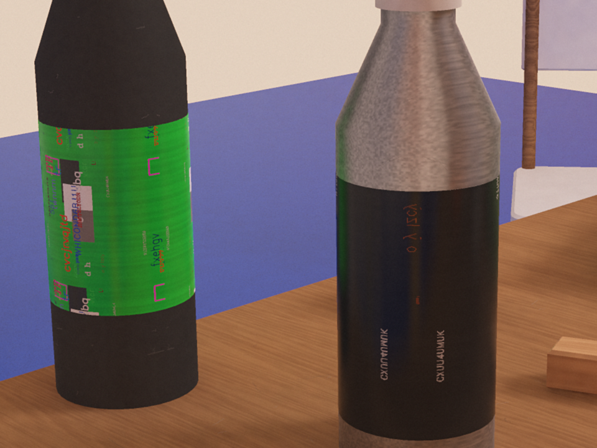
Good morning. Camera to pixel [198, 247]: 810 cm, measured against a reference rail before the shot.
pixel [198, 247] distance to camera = 810 cm.
